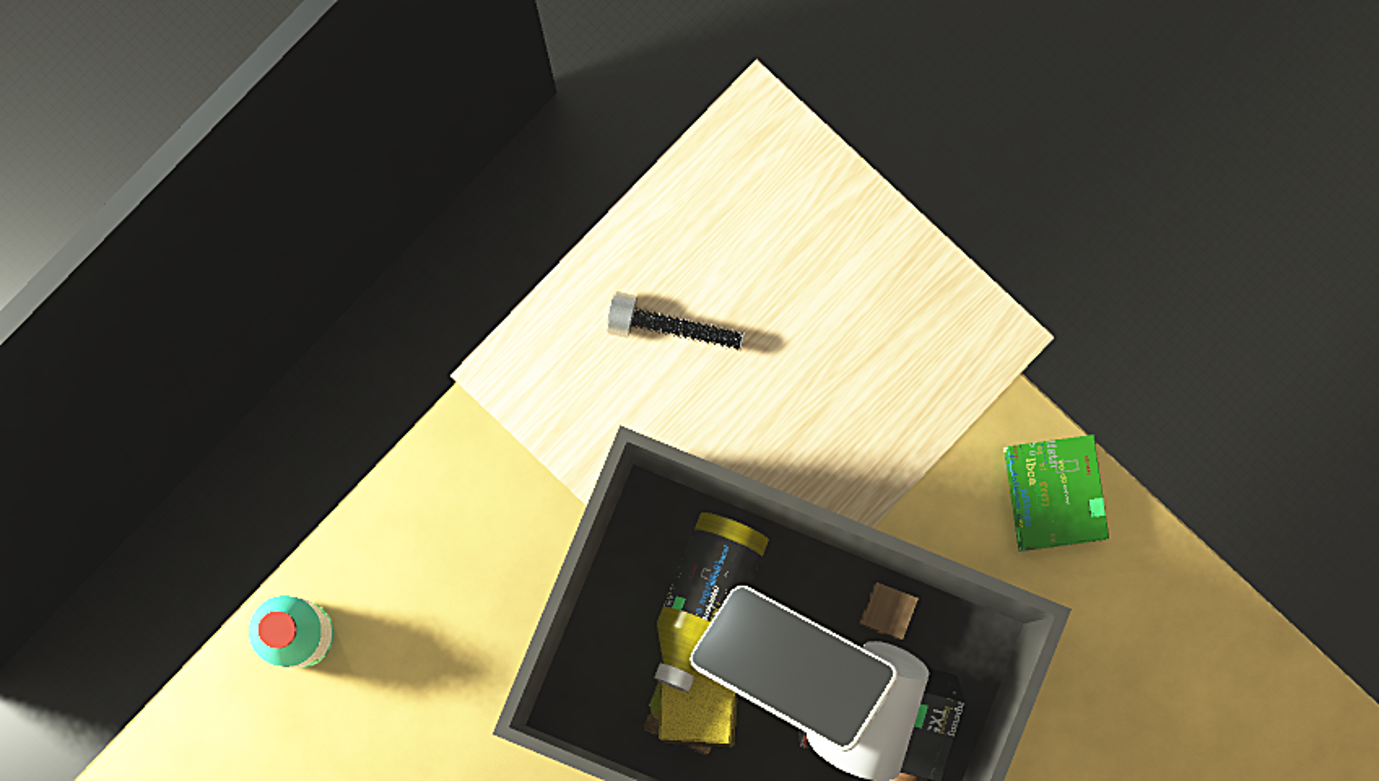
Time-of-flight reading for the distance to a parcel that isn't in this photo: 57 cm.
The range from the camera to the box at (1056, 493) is 245 cm.
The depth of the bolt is 246 cm.
